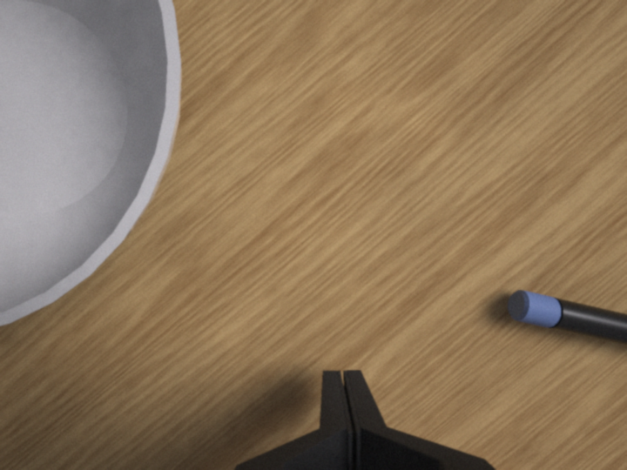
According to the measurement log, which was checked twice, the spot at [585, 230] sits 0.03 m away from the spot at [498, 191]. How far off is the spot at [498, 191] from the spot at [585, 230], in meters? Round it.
0.03 m
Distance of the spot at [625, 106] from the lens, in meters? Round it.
0.1 m
